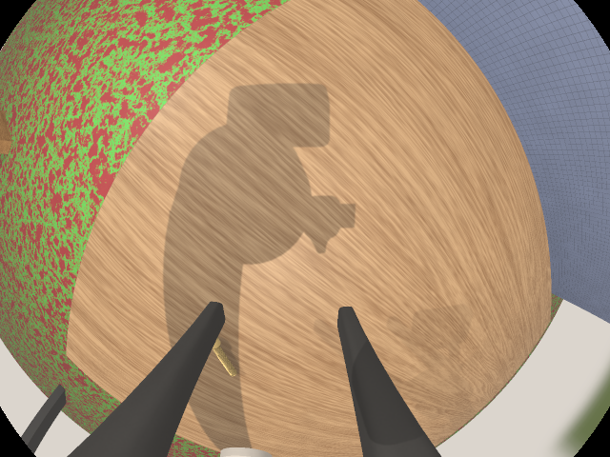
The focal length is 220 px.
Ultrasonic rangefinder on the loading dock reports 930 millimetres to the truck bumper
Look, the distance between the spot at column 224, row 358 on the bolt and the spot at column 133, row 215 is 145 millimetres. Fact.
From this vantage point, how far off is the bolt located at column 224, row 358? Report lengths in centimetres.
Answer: 16.4
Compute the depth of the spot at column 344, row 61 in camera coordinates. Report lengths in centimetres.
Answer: 13.8
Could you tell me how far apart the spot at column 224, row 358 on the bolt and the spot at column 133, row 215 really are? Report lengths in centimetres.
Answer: 14.5
